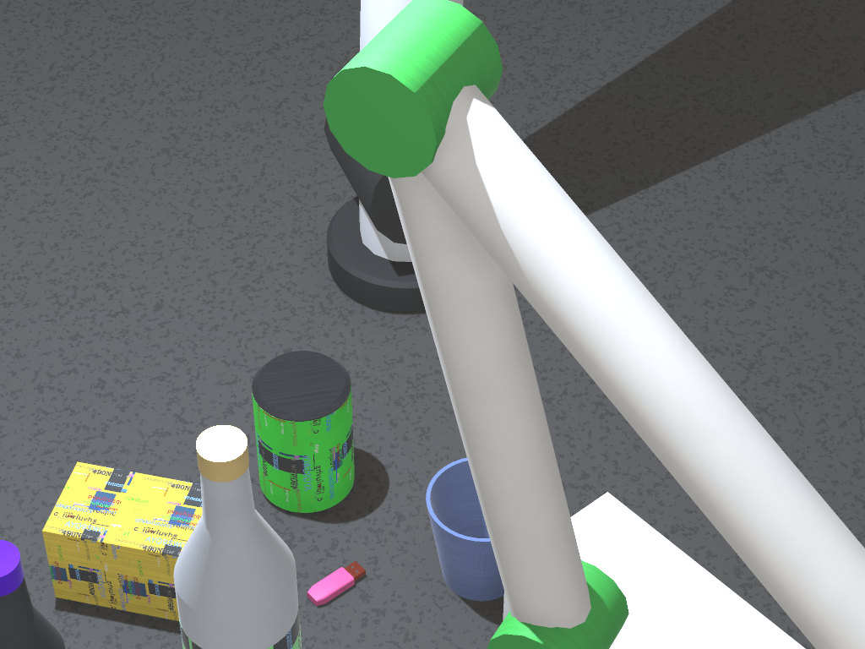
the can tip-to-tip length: 126 mm
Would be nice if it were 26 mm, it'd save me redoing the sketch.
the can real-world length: 126 mm
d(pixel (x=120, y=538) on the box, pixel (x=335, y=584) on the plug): 165 mm
